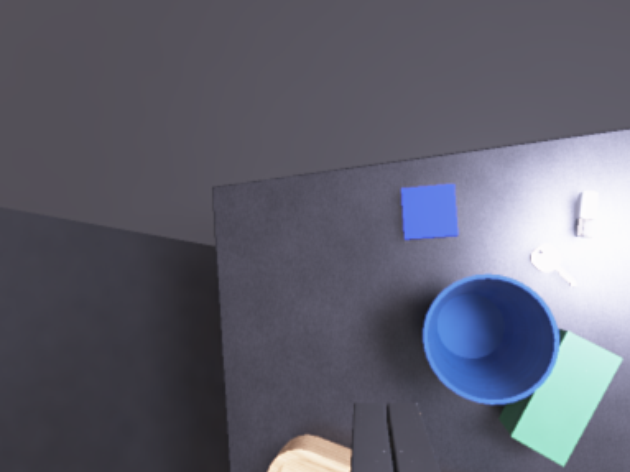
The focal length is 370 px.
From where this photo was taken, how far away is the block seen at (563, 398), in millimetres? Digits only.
267
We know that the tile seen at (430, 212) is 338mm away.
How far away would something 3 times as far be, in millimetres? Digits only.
1014
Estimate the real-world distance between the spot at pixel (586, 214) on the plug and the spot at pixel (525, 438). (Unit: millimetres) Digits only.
192
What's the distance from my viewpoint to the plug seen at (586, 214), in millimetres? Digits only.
303
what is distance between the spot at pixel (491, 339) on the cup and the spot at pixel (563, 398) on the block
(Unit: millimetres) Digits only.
68
